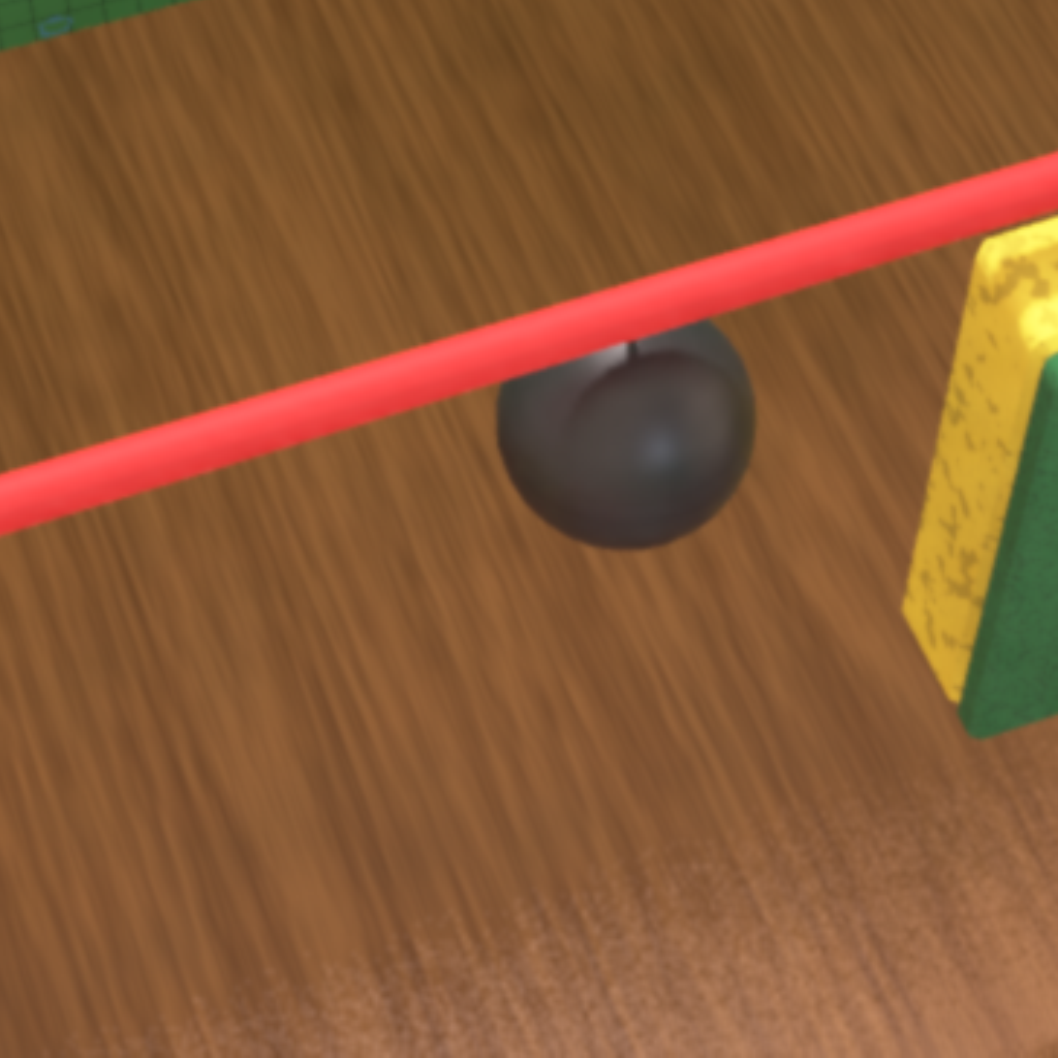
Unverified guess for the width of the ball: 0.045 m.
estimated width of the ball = 0.034 m
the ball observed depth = 0.432 m
